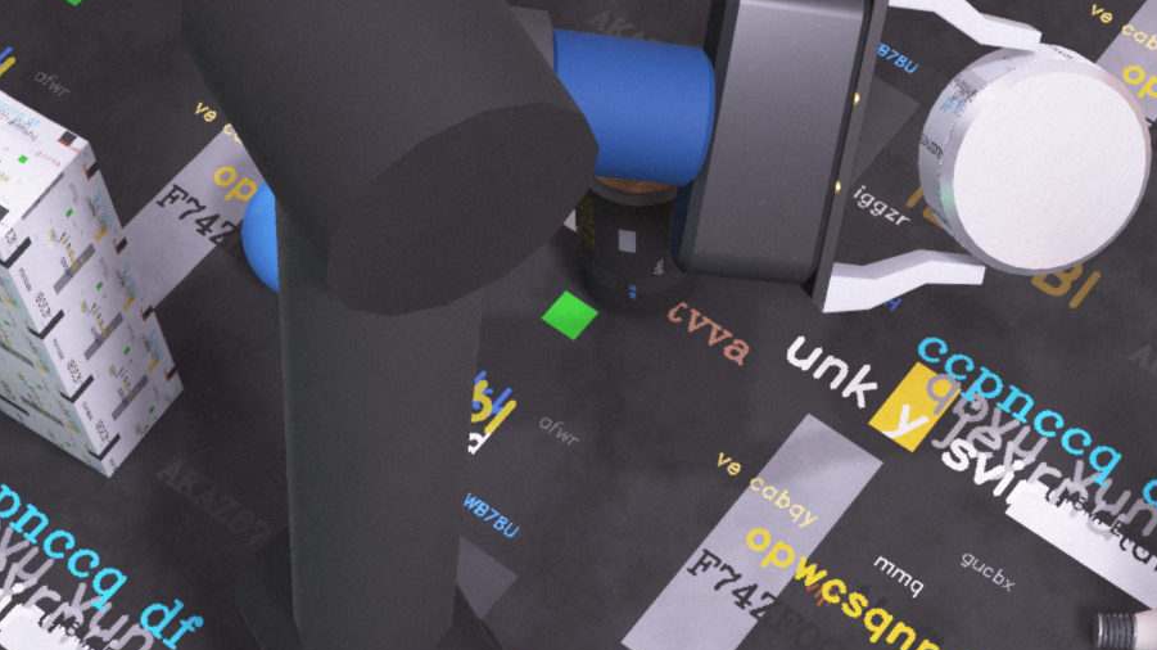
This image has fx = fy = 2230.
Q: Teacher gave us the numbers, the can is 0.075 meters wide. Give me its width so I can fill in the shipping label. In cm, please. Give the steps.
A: Real span = 7.5 cm, as given
No estimate is needed, so the answer is 7.5 cm.
